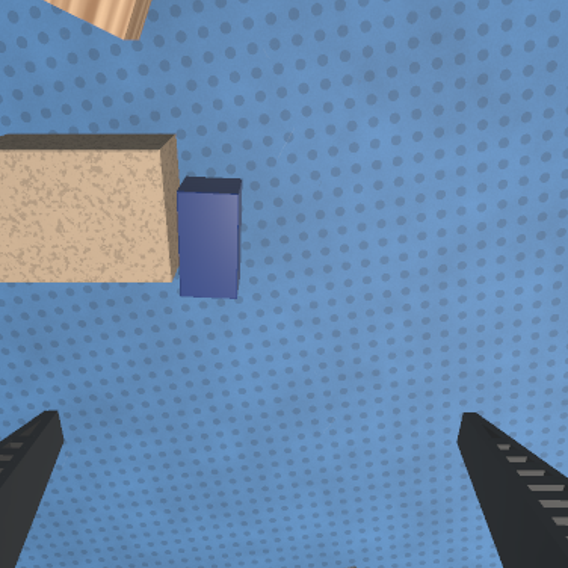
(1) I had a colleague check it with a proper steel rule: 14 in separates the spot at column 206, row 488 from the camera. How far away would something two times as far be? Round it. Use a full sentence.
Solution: That comes to 28 in.
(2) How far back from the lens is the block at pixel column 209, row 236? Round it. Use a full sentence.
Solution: The block at pixel column 209, row 236 is at a depth of 10 in.
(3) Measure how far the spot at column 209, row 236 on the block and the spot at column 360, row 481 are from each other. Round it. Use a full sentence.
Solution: Taking depth into account, the spot at column 209, row 236 on the block and the spot at column 360, row 481 are 8 in apart.
